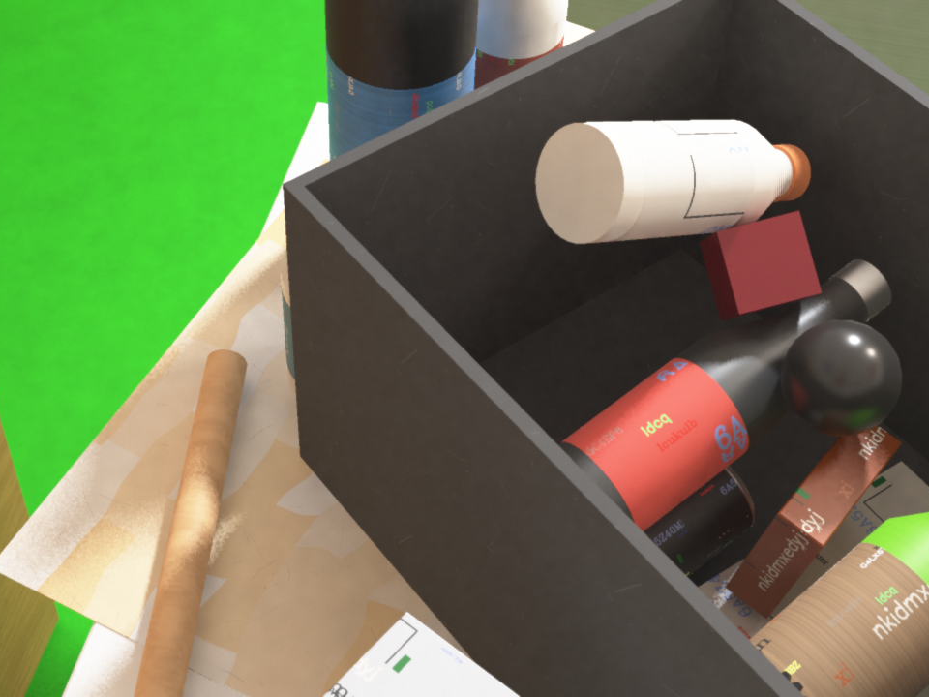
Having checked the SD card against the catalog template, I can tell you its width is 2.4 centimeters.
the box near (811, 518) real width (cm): 2.6
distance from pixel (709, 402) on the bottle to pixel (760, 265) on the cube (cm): 7.3
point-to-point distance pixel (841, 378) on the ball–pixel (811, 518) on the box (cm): 7
